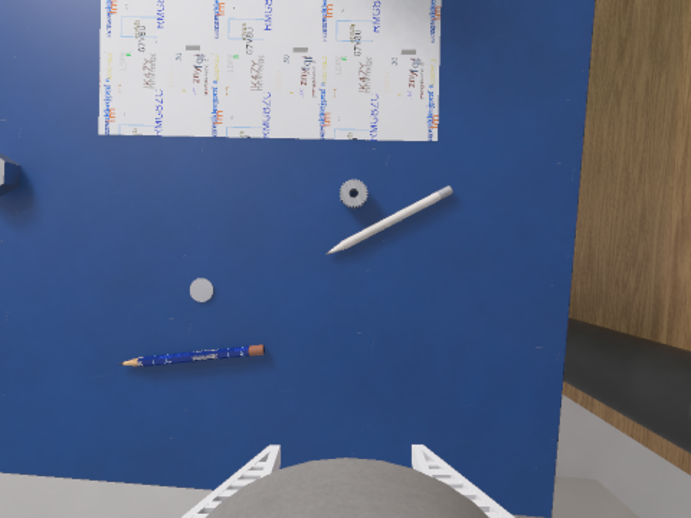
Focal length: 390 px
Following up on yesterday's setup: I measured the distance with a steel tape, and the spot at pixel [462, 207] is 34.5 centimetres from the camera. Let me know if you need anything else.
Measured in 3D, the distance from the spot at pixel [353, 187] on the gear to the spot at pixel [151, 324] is 21.3 centimetres.
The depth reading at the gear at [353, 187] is 33 centimetres.
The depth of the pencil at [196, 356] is 33.7 centimetres.
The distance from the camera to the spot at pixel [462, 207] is 34.5 centimetres.
